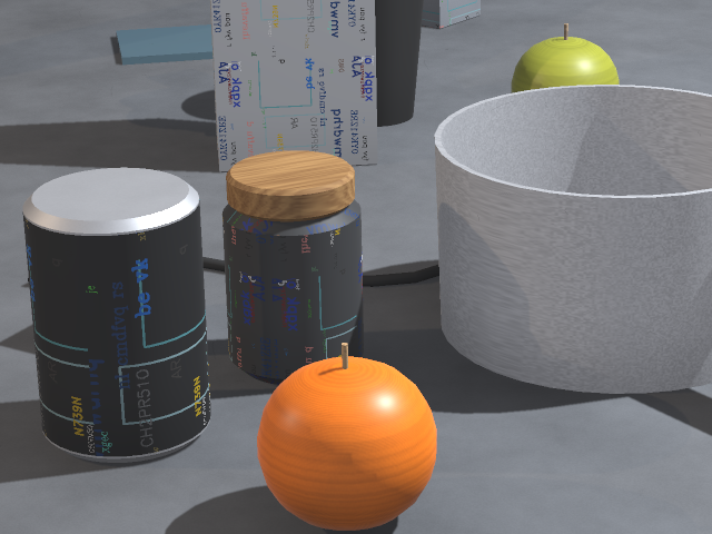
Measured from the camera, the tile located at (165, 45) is 1440 mm away.
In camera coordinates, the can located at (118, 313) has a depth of 817 mm.
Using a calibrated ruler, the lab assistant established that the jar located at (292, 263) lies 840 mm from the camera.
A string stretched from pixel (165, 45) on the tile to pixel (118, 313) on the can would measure 617 mm.
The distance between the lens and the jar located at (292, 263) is 840 mm.
